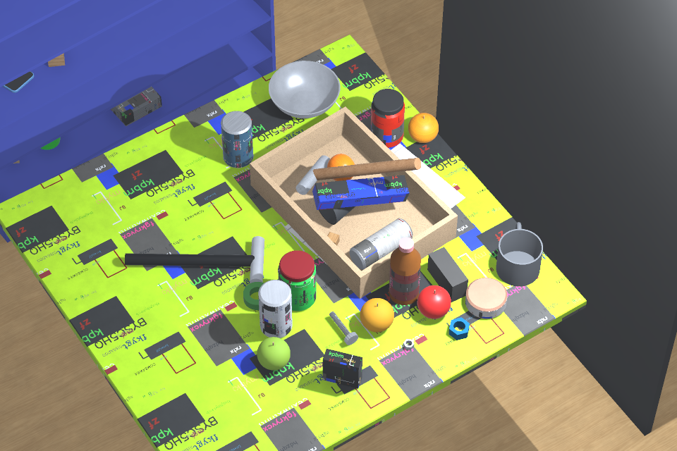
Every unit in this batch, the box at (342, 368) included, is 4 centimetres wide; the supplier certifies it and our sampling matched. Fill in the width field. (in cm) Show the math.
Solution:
True size = 4.0 cm, as given
So the width is 4.0 cm.
